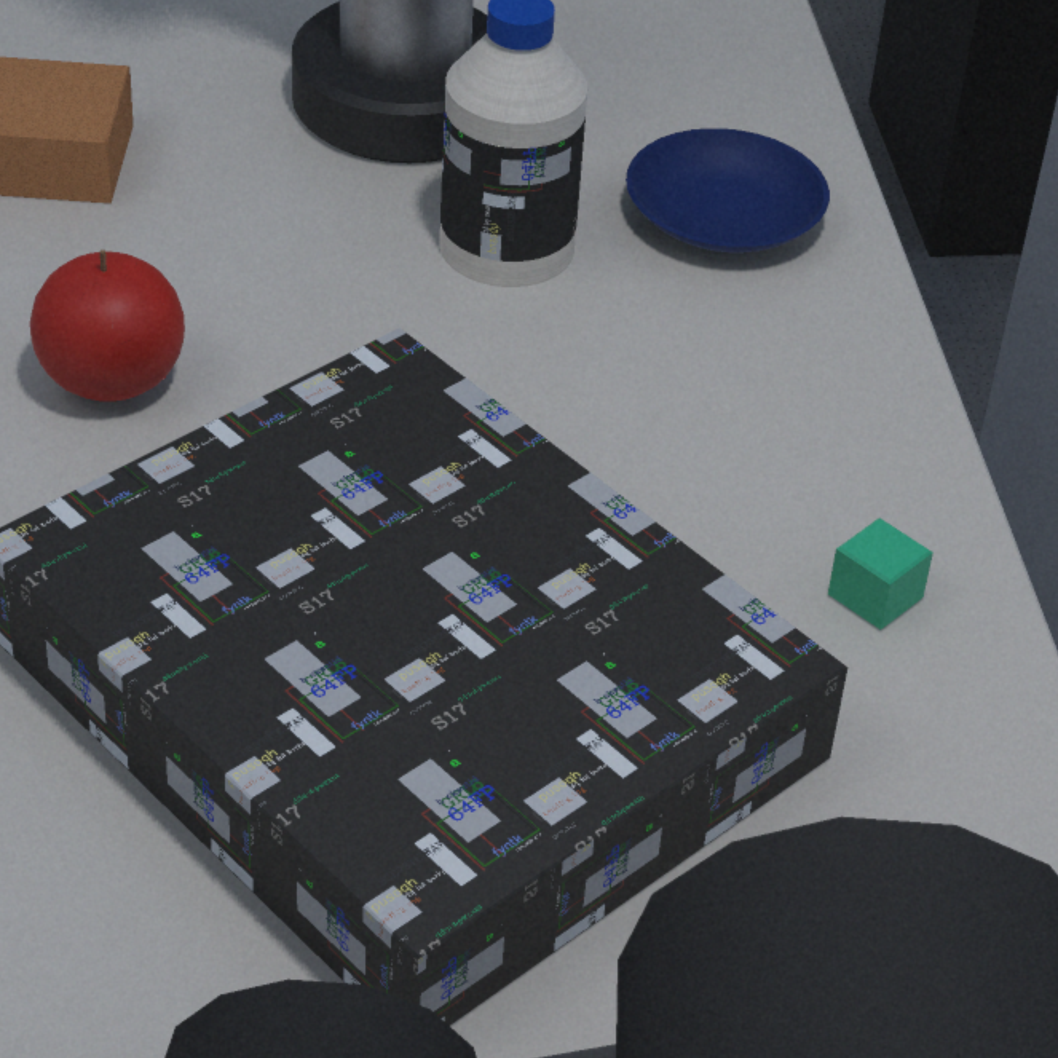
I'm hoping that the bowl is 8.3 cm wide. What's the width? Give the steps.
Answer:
Depth ~ 124.6 cm
Edge pixels: (627, 189), (829, 189)
Span in pixels = 829 - 627 = 202 px
Focal length ~ 2550 px
True span = depth * span in pixels / focal length = 124.6 * 202 / 2550 = 9.9 cm
